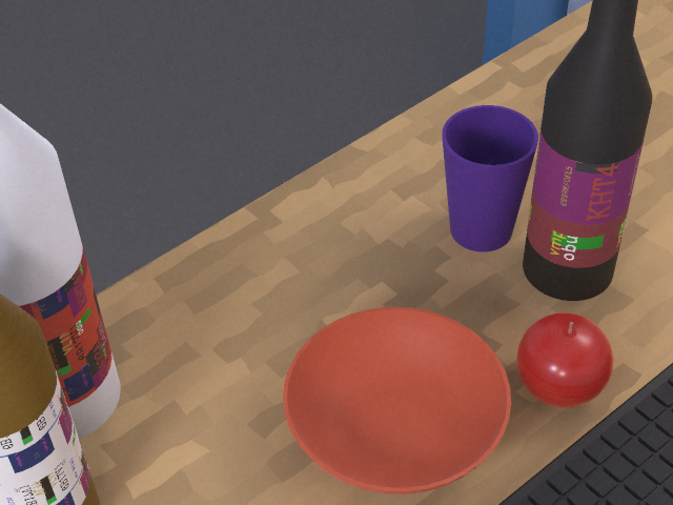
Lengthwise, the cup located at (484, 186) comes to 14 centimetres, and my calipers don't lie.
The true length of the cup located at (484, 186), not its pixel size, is 14 centimetres.
